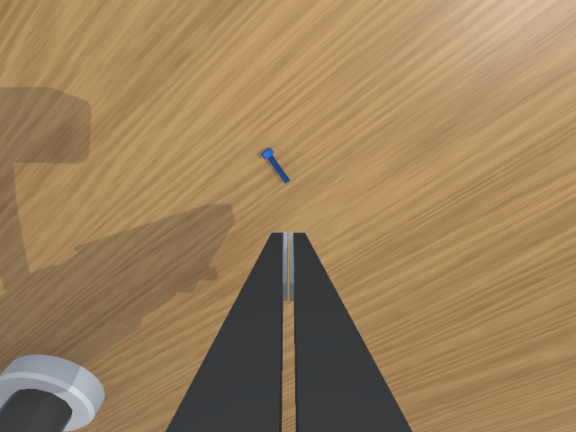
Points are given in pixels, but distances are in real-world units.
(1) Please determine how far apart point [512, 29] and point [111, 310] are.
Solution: 31.5 centimeters.
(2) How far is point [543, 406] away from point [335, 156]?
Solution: 32.1 centimeters.
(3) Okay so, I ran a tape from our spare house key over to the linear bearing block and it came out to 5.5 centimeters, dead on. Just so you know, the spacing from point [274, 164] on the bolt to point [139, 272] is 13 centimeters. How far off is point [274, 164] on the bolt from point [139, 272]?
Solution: 13 centimeters.
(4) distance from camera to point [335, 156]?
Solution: 17.1 centimeters.
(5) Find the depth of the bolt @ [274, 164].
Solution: 17 centimeters.
